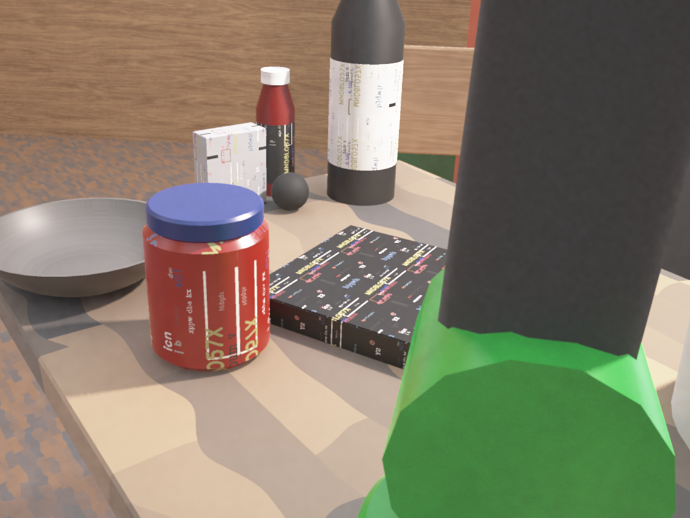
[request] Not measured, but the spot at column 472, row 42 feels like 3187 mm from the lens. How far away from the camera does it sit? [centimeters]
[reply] around 288.6 centimetres
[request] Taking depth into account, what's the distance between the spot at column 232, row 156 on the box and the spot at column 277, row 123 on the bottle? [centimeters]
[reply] around 6.8 centimetres
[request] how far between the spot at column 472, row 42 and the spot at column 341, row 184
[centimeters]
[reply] around 224.7 centimetres
